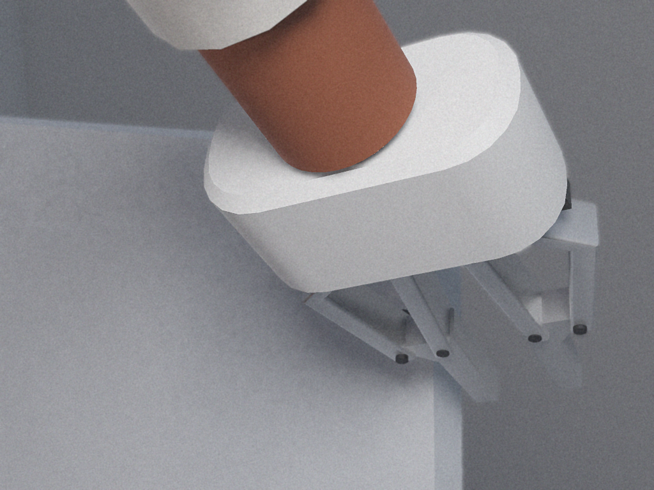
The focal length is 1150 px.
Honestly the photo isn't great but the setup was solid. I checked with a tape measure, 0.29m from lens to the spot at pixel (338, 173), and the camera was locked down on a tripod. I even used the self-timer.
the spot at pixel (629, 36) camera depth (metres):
2.27
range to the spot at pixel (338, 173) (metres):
0.29
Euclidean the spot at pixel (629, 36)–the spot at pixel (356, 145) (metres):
2.11
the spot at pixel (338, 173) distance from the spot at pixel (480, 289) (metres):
2.35
